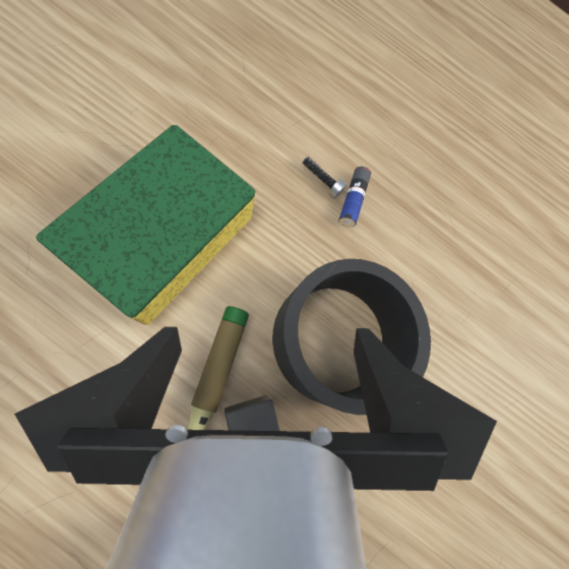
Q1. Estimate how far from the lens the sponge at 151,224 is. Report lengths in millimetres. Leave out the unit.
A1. 192

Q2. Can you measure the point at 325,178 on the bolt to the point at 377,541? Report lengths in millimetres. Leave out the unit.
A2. 258

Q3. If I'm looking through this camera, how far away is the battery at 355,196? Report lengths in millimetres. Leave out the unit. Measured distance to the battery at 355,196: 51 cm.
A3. 510

